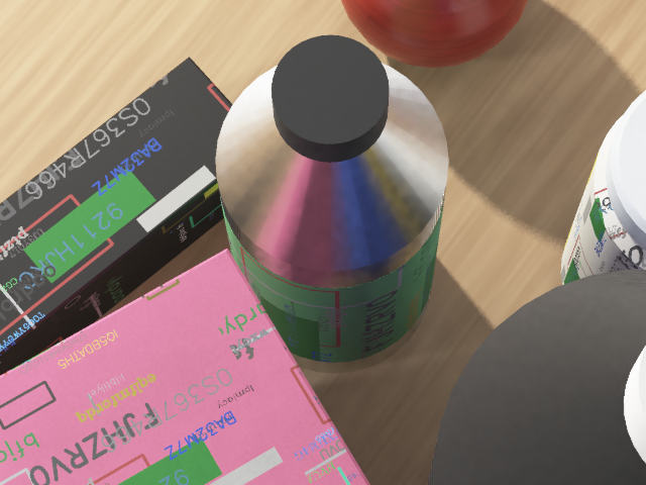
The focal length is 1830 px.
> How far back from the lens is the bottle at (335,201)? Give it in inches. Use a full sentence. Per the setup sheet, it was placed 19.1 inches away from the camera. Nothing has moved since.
In camera coordinates, the bottle at (335,201) has a depth of 19.1 inches.
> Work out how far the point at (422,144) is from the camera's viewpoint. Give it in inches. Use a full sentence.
The point at (422,144) has a depth from the camera of 19.6 inches.
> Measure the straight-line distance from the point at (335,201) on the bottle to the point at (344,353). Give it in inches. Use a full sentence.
A string stretched from the point at (335,201) on the bottle to the point at (344,353) would measure 4.4 inches.
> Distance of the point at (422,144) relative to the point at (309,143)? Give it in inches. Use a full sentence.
Measured point to point, the point at (309,143) and the point at (422,144) are 1.9 inches apart.
